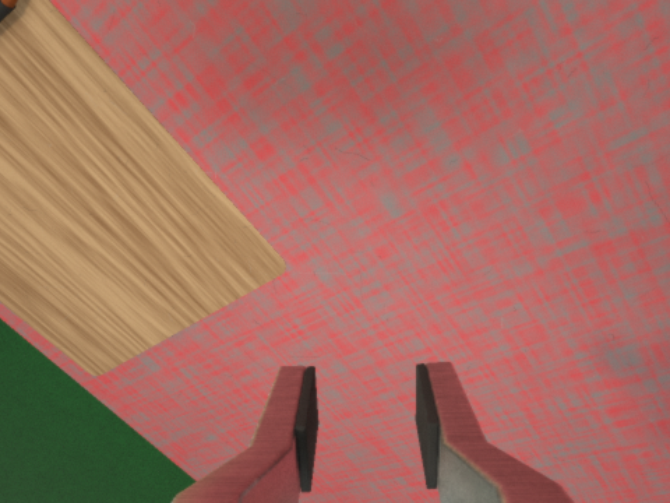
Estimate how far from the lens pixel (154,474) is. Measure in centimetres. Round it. 222 centimetres
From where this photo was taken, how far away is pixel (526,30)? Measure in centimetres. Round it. 20 centimetres
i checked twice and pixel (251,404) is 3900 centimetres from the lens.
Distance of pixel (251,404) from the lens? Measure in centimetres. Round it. It looks closer to 38 centimetres, so I'd double-check that 3900 centimetres.
